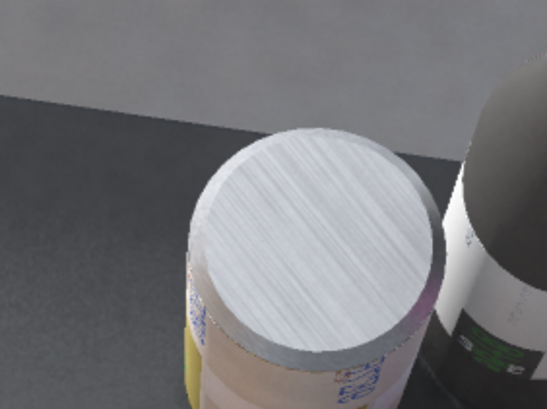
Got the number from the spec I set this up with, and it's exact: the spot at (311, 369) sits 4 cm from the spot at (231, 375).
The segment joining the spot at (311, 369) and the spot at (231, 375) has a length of 4 cm.
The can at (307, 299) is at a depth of 61 cm.
